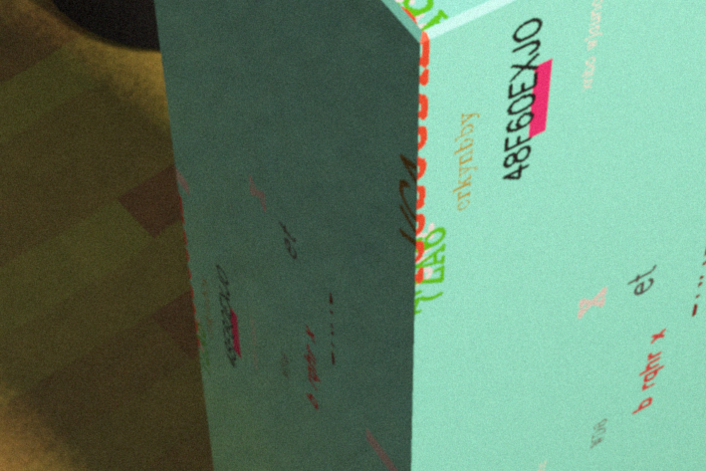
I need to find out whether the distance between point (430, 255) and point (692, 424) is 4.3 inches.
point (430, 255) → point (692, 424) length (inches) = 3.8
